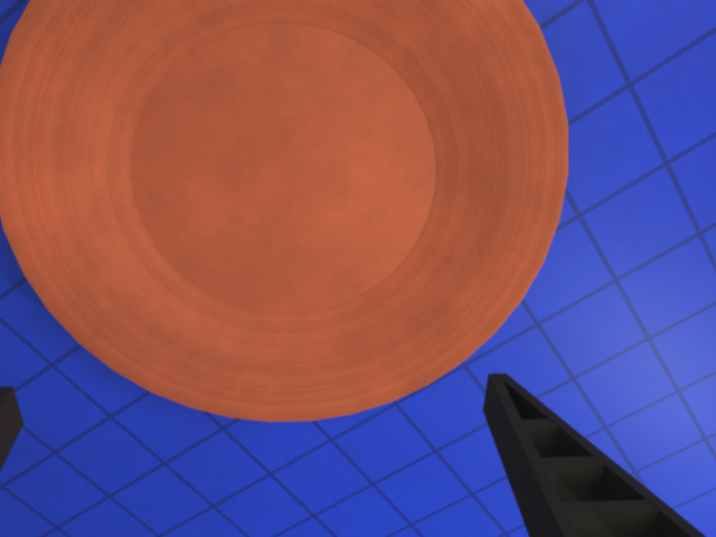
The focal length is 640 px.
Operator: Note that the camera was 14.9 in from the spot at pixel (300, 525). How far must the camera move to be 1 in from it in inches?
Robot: 13.9 in
